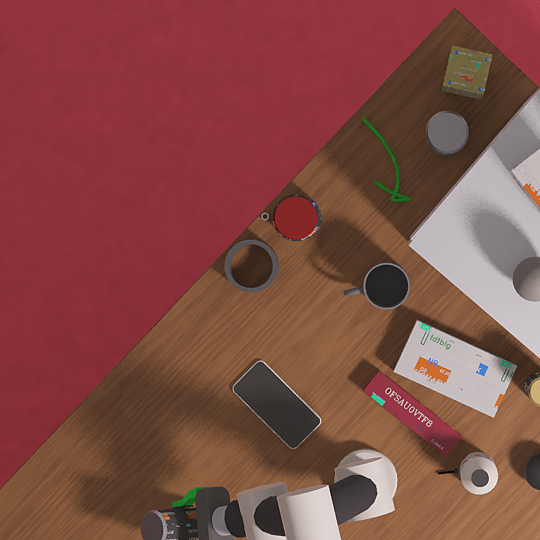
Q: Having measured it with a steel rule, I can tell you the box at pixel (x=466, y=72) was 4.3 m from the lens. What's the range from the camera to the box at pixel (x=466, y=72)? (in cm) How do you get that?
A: Distance from the camera = 430.0 cm (from the question)
No estimate is needed, so the answer is 430.0 cm.
